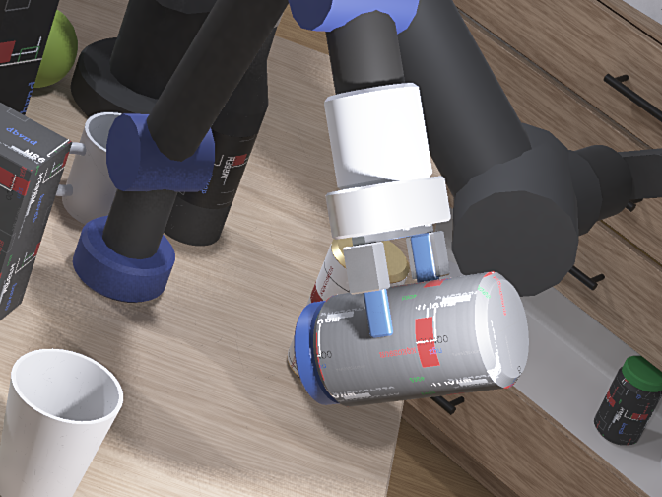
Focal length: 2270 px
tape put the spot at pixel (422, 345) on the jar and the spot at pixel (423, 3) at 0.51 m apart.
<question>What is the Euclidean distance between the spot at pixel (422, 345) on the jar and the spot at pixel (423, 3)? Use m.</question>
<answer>0.51 m</answer>
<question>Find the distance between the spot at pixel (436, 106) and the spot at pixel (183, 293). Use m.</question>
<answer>0.26 m</answer>
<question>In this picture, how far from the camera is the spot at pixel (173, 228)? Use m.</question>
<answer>1.95 m</answer>
